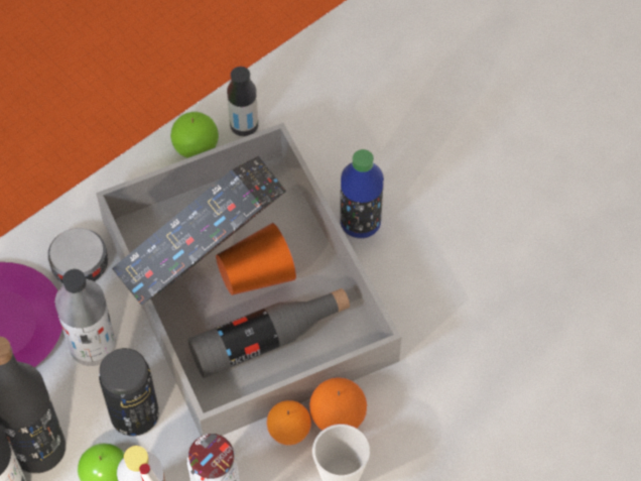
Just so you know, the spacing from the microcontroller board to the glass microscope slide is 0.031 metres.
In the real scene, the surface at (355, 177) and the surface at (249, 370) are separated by 0.31 metres, point to point.
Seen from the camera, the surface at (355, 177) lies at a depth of 2.12 metres.
